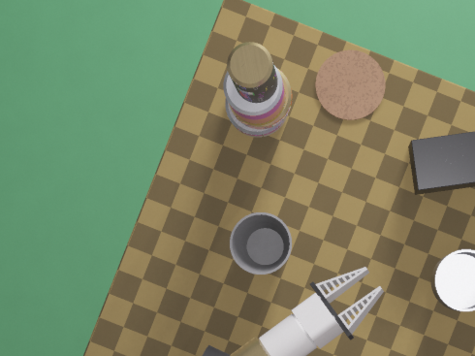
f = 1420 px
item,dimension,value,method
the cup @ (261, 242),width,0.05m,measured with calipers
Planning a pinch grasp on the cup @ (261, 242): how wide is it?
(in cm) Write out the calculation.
Actual size = 5.0 cm (from the question)
So the width is 5.0 cm.
